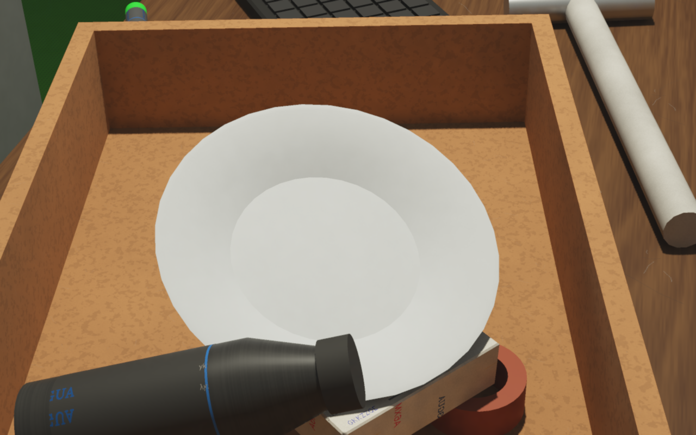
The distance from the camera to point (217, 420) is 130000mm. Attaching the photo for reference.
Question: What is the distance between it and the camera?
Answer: About 453mm, going by the photo. Is 130000mm a typo?

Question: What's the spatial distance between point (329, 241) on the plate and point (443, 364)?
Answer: 84mm.

